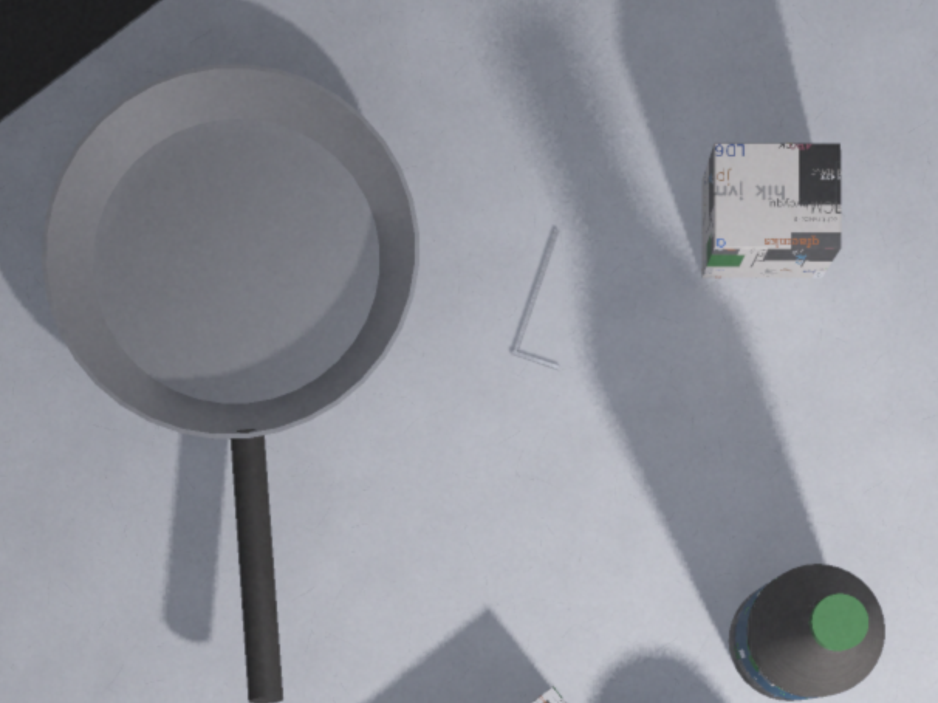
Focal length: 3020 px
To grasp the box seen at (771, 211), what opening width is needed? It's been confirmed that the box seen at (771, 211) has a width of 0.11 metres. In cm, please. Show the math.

Actual span ~ 11.0 cm (as stated)
Answer: 11.0 cm
